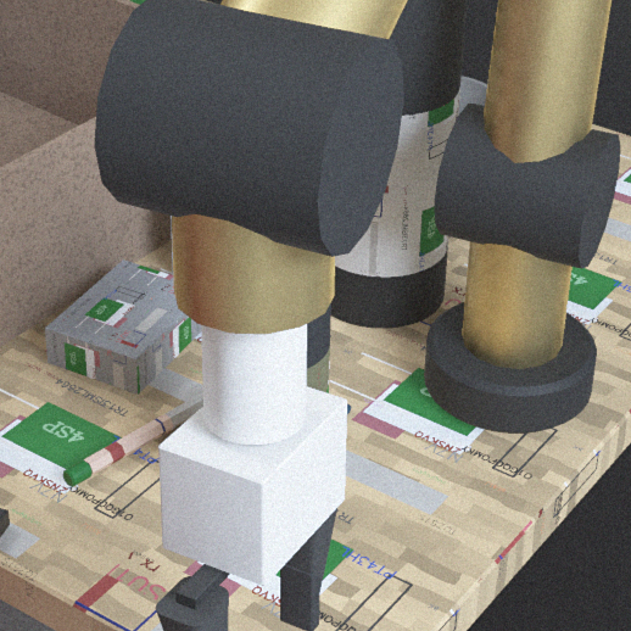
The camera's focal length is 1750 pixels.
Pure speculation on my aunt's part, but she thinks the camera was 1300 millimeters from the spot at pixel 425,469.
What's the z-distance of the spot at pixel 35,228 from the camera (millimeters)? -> around 1087 millimeters
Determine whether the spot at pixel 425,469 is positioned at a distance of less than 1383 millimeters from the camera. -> yes
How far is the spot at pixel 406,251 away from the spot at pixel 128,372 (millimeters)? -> around 190 millimeters
